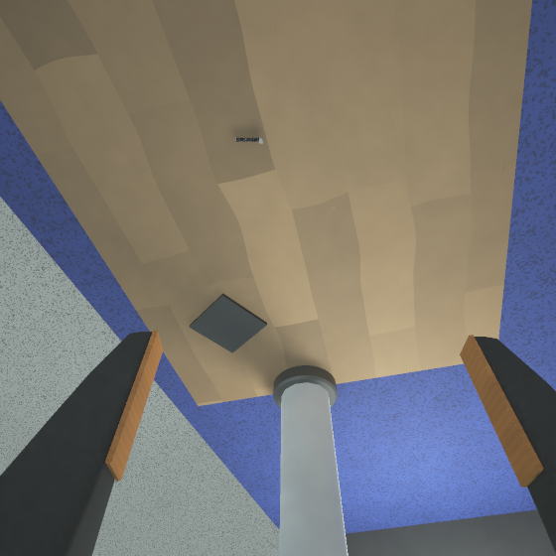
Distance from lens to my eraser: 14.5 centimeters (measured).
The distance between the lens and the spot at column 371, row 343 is 49.3 centimeters.
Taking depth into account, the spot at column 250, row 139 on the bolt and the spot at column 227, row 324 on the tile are 22.7 centimeters apart.
